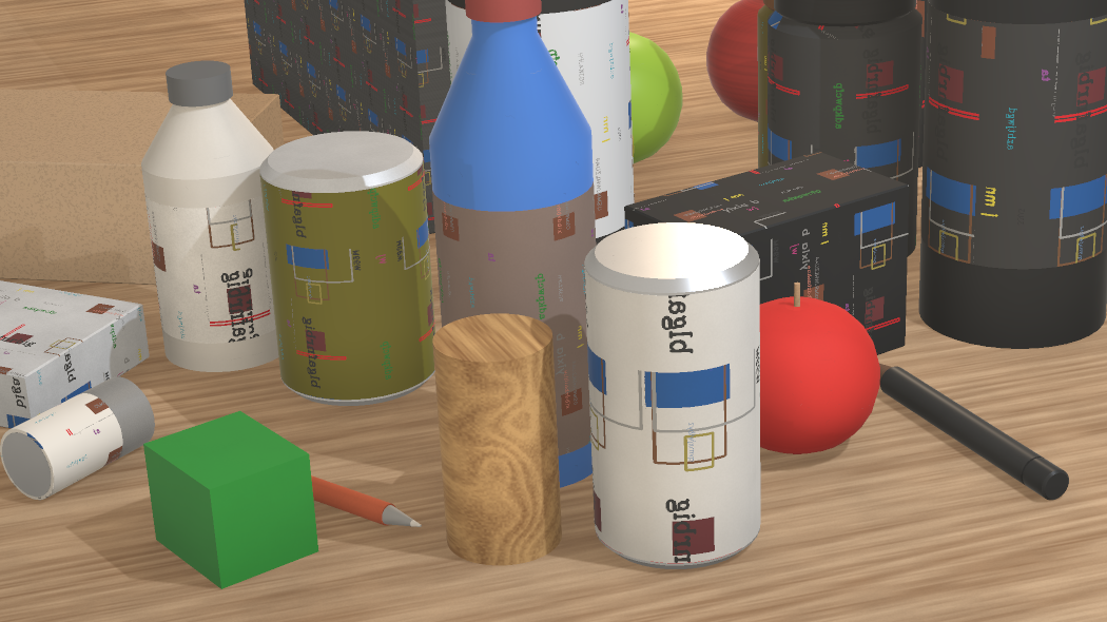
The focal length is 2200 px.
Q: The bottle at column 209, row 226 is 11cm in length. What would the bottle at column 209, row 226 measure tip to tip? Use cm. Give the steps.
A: True size ≈ 11.0 cm (given)
There's nothing to calculate: the length is 11.0 cm.
